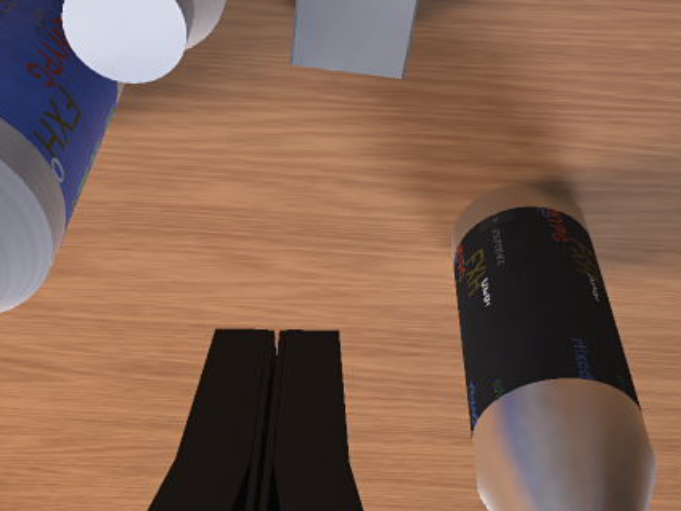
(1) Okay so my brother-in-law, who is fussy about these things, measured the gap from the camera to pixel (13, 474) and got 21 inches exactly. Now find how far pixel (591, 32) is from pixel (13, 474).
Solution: 15.8 inches
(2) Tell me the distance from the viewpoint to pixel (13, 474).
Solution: 21 inches
